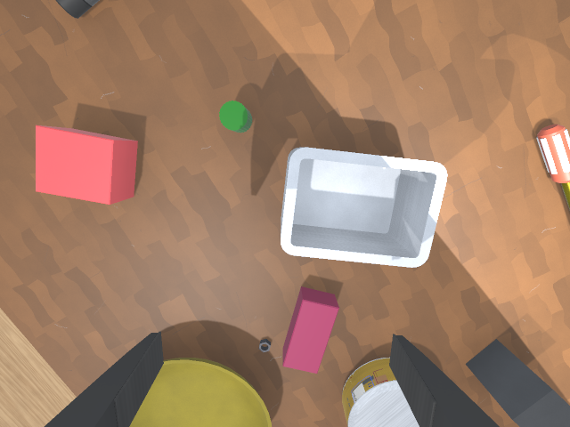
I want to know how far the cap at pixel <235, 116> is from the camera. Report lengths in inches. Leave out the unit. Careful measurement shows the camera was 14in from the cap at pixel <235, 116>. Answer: 14
